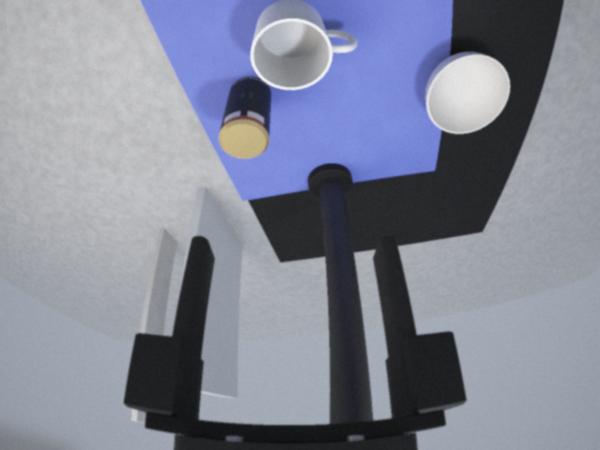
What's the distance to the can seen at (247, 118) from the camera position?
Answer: 358 millimeters
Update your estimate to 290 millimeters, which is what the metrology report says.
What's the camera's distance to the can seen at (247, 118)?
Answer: 290 millimeters
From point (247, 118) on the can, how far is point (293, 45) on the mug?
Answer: 110 millimeters
